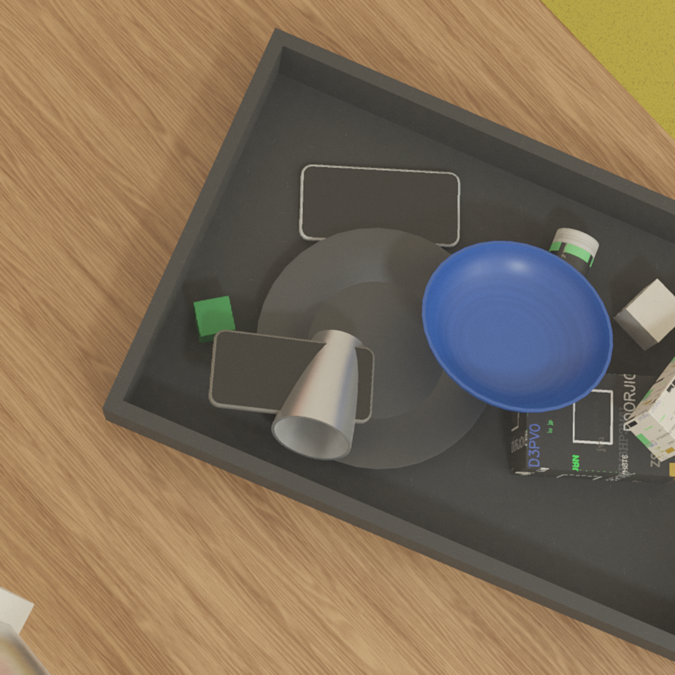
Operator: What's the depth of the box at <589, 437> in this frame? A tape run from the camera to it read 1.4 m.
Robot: Along the camera's viewing axis, the box at <589, 437> is 1.4 m out.
